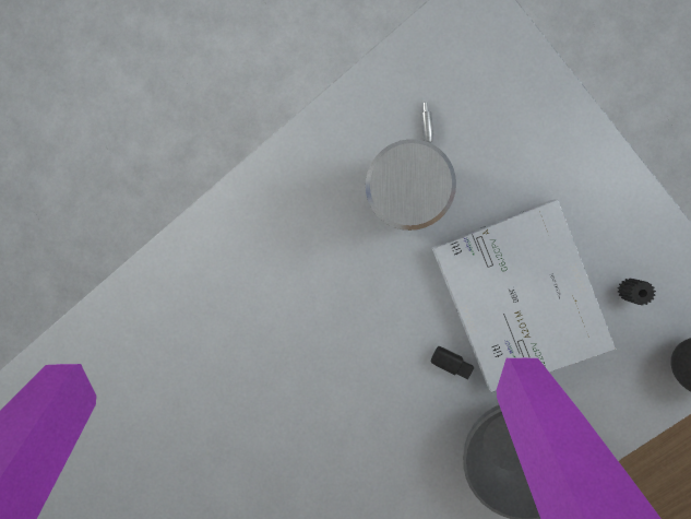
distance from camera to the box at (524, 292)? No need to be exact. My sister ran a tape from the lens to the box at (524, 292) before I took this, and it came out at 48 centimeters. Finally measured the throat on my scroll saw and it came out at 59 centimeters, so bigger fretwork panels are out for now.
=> 48 centimeters.
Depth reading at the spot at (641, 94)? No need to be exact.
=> 111 centimeters.
